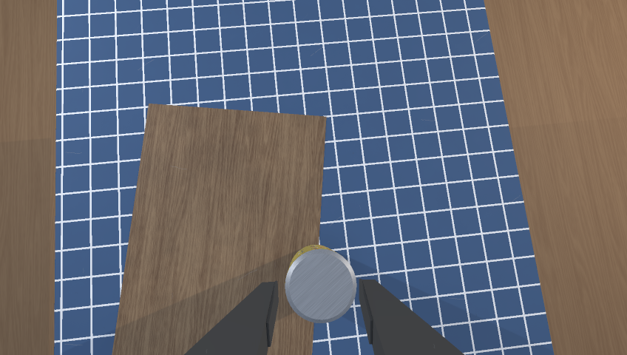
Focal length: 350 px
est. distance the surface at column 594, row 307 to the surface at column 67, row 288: 144.1cm
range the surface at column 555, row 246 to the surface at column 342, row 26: 111.4cm
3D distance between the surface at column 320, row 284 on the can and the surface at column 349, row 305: 3.2cm
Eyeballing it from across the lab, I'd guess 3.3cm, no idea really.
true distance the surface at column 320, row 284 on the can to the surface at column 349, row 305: 3.2cm
